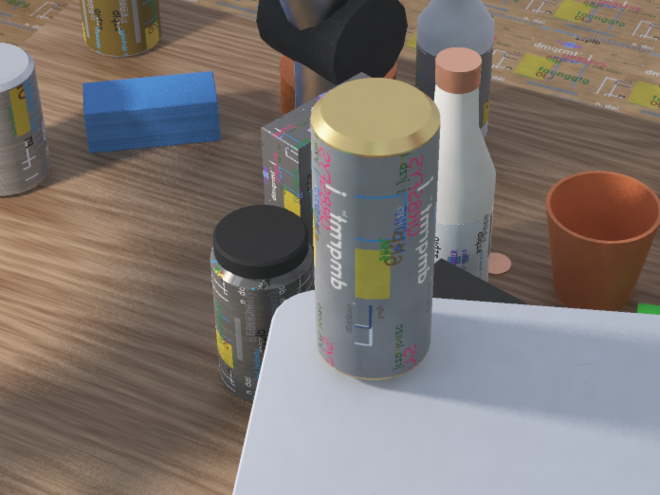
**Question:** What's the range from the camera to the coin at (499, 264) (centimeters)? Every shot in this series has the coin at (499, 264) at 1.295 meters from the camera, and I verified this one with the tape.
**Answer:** 129.5 cm

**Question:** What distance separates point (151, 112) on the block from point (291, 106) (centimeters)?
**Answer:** approximately 13.7 cm

